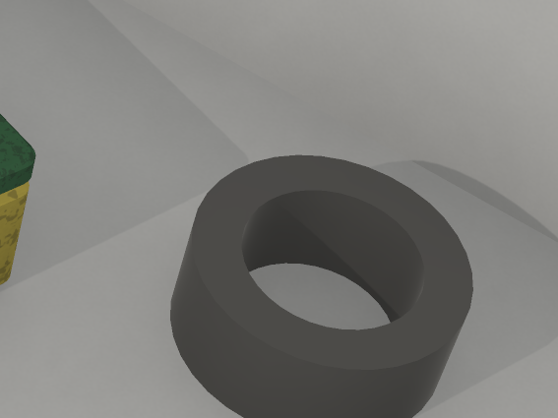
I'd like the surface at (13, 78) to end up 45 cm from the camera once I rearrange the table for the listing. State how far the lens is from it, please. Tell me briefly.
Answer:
Roughly 43.9 cm.
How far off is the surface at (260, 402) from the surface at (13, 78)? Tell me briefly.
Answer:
8.8 cm or so.
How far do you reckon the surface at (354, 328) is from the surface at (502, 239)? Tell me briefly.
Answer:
~4 cm
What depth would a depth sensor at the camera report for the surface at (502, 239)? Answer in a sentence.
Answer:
It's roughly 43.9 cm from the lens.
